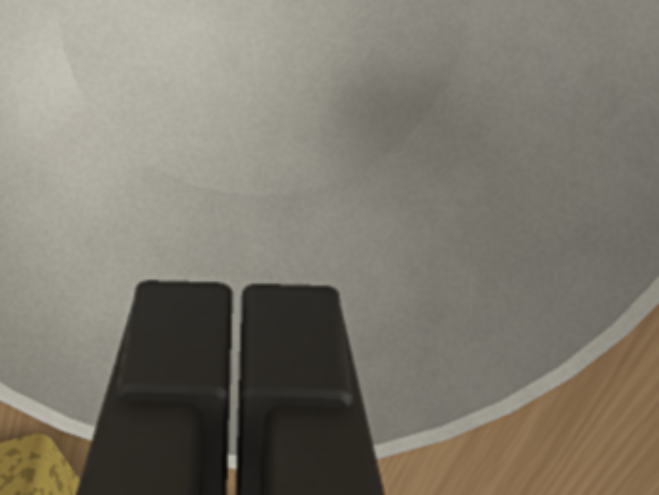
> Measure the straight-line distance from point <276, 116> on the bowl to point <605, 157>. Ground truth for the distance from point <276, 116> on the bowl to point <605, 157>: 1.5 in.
1.5 in
